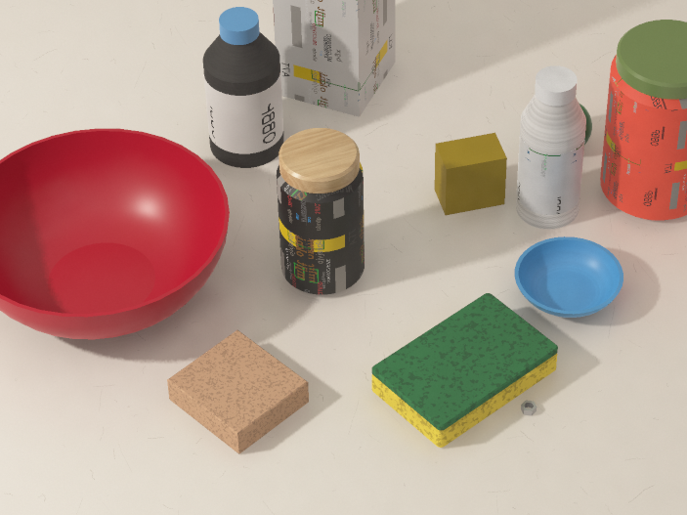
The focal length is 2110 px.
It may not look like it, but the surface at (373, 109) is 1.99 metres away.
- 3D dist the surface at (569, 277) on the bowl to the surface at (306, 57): 0.33 metres
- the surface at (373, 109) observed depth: 1.99 metres
